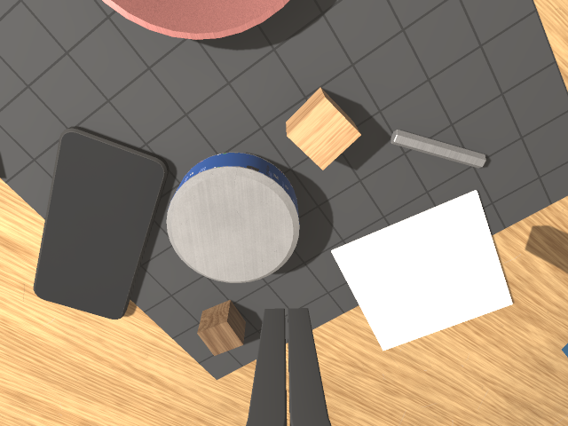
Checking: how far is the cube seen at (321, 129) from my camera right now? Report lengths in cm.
24.4
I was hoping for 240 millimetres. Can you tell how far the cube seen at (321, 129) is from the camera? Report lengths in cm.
24.4
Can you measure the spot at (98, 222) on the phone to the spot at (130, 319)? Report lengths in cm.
9.5
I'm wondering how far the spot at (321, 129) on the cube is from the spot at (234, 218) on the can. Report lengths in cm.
7.6
